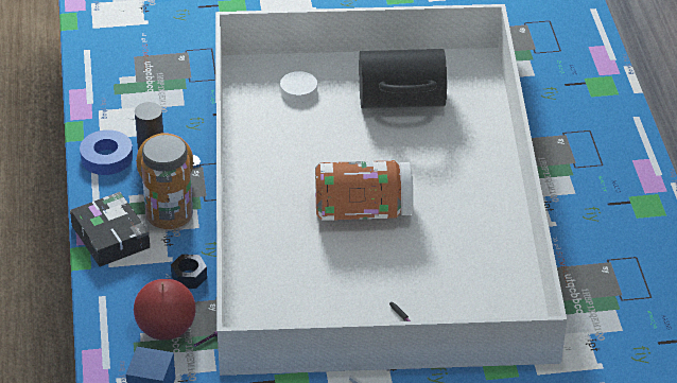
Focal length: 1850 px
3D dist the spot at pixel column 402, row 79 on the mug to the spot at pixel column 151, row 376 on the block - 1.9 ft
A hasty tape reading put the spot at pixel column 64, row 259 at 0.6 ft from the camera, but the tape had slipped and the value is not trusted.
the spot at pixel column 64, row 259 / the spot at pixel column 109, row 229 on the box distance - 3 ft
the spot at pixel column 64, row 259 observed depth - 10.4 ft
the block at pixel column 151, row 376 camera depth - 6.9 ft
